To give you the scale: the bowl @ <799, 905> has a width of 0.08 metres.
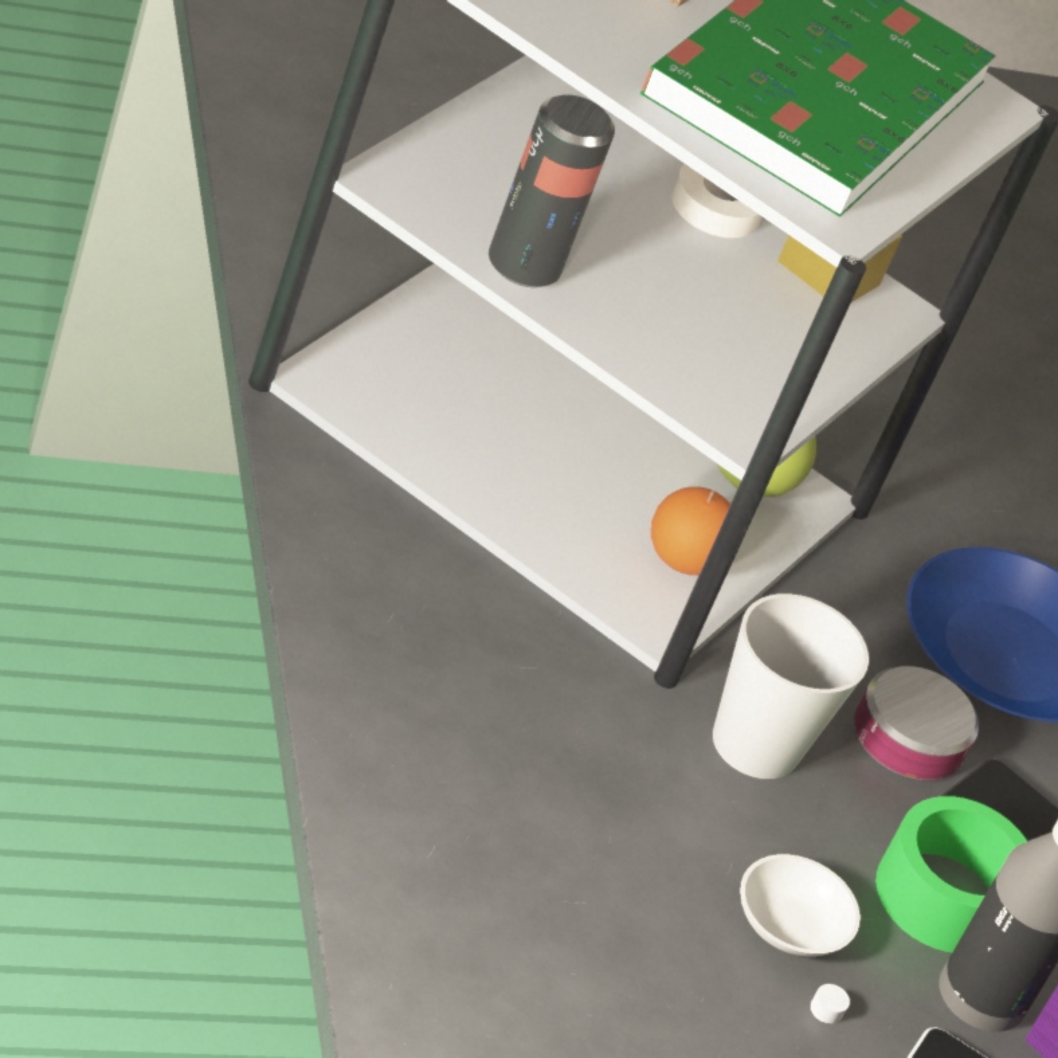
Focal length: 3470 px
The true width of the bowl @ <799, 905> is 0.08 metres.
